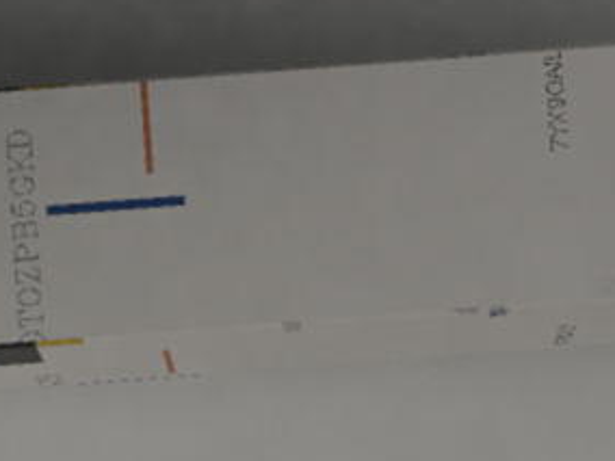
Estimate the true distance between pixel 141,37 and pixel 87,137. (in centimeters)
5.3

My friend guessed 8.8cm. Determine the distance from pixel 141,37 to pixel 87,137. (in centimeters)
5.3

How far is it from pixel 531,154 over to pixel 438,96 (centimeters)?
1.8

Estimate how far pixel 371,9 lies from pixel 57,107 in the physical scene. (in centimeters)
7.3

